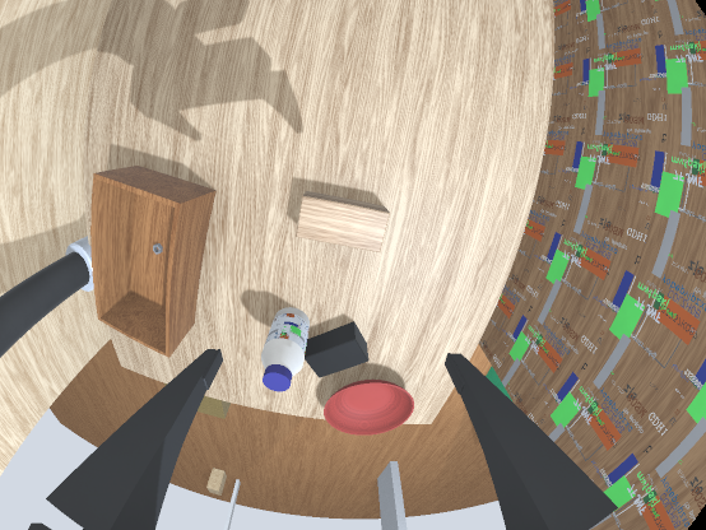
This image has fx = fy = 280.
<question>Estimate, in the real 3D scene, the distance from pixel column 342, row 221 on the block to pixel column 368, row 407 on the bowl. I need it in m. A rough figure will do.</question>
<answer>0.34m</answer>
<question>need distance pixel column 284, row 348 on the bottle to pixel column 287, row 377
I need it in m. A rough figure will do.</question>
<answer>0.03m</answer>
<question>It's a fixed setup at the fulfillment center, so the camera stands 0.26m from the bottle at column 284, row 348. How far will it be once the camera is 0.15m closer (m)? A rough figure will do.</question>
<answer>0.11m</answer>
